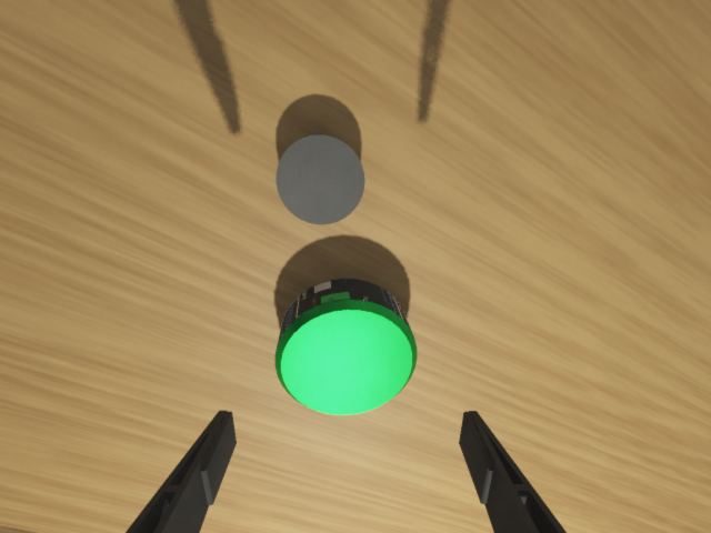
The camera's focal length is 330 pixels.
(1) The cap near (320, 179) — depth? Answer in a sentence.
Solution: The distance between the lens and the cap near (320, 179) is 16.7 cm.
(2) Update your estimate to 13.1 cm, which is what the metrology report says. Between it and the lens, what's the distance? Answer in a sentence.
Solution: The scene depth at the cap near (320, 179) is 13.1 cm.
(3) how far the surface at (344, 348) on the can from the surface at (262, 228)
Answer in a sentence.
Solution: The vector from the surface at (344, 348) on the can to the surface at (262, 228) has a length of 6.6 cm.
